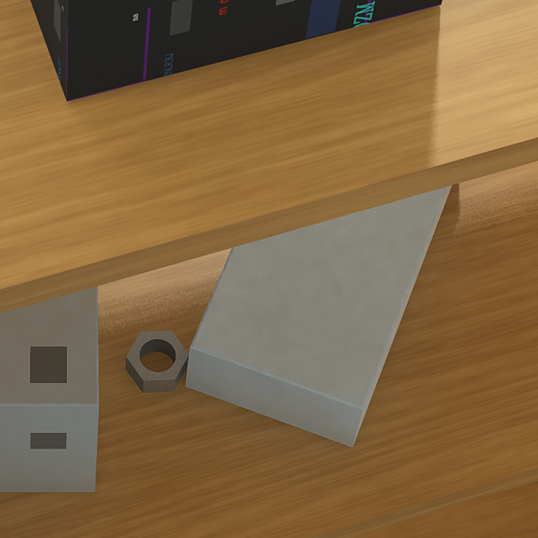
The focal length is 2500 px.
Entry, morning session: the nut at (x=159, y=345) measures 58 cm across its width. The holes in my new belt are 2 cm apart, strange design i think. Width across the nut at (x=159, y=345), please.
Roughly 2.2 cm. The 58 cm figure must have the wrong number or unit.
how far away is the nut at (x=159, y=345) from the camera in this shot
88.5 cm
